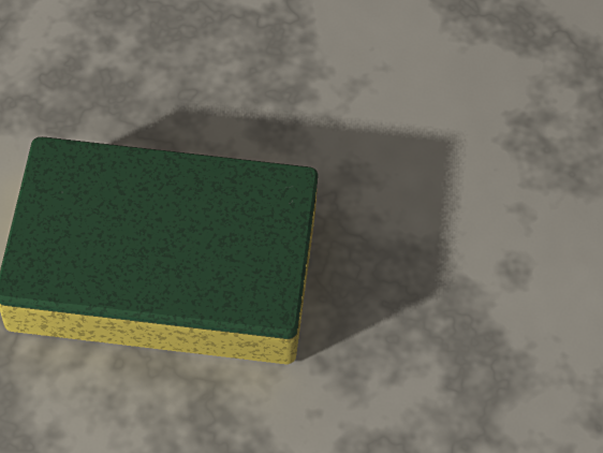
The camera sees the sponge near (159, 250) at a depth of 53.9 centimetres.
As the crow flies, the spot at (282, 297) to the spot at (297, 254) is 1.7 centimetres.
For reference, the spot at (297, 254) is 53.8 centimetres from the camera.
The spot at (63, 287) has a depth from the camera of 52.9 centimetres.
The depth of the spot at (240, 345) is 53.5 centimetres.
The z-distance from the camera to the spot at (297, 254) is 53.8 centimetres.
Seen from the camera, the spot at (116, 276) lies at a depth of 53.2 centimetres.
